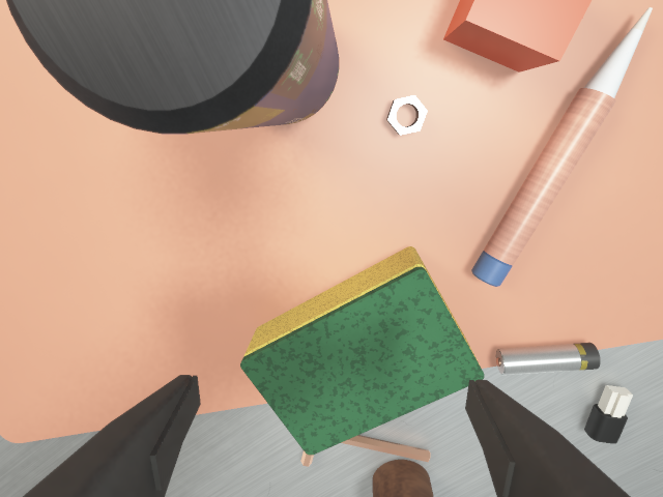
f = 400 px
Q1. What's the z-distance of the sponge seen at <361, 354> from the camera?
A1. 19.2 cm.

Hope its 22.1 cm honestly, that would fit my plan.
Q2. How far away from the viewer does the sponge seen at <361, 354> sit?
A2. 19.2 cm.

